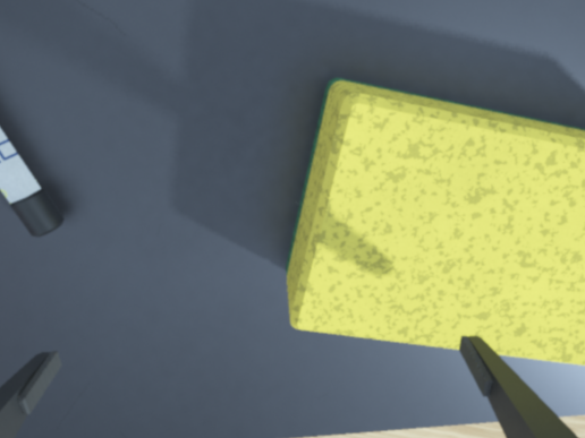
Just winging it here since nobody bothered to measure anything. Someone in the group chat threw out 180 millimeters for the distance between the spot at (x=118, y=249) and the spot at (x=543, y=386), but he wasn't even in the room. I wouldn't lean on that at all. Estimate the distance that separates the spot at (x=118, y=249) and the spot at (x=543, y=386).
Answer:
176 millimeters
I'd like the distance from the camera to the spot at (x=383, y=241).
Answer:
113 millimeters
